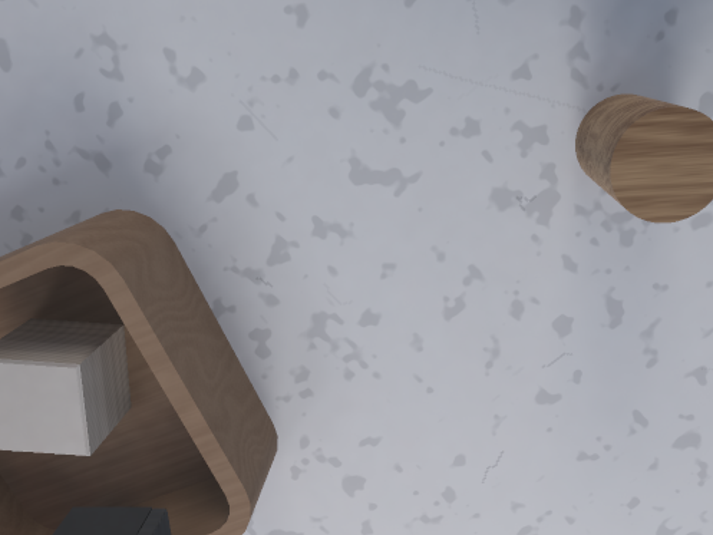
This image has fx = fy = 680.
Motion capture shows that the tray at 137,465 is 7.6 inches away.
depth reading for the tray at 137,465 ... 7.6 inches
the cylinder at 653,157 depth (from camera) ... 4.8 inches
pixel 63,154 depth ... 6.7 inches
